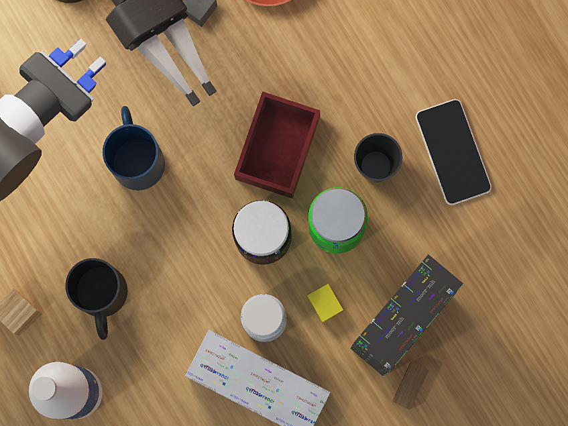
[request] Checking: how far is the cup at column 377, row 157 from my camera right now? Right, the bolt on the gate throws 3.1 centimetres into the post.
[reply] 243 centimetres
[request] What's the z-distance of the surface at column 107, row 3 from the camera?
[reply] 247 centimetres
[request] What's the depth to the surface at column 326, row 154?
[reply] 244 centimetres
